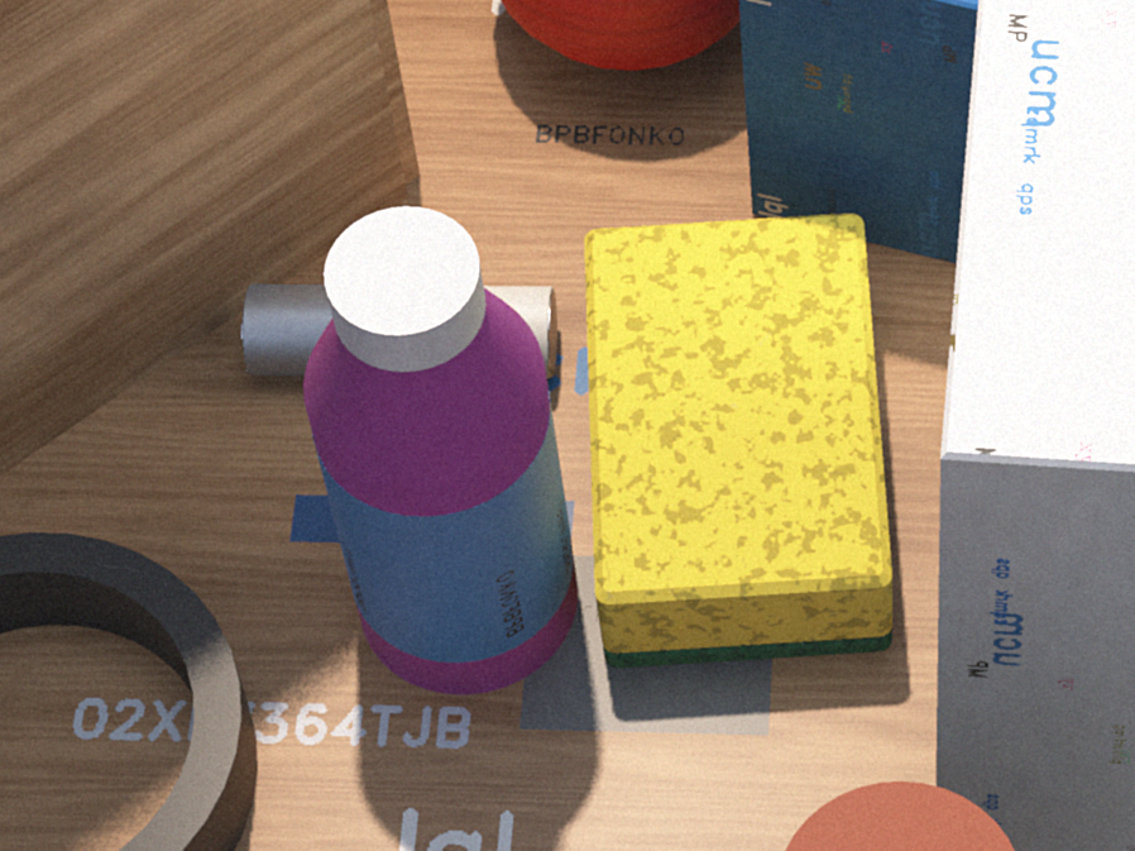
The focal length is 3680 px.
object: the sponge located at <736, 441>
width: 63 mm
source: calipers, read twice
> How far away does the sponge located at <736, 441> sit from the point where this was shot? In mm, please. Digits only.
802
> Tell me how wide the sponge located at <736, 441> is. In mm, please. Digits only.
63
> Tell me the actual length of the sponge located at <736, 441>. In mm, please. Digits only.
101
